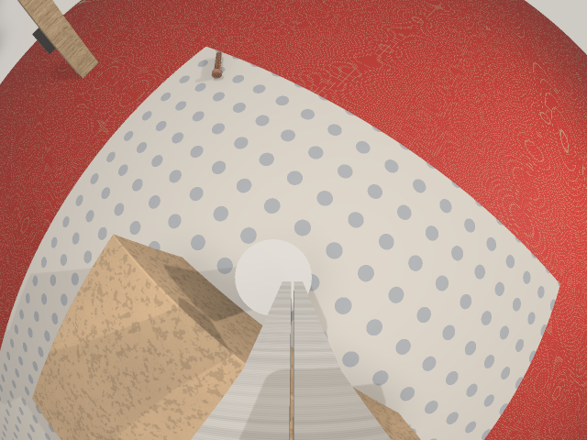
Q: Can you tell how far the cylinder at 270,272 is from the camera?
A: 12.1 cm
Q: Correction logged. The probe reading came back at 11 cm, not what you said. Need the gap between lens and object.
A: 11 cm
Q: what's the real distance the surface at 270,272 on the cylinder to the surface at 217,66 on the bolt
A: 23.6 cm
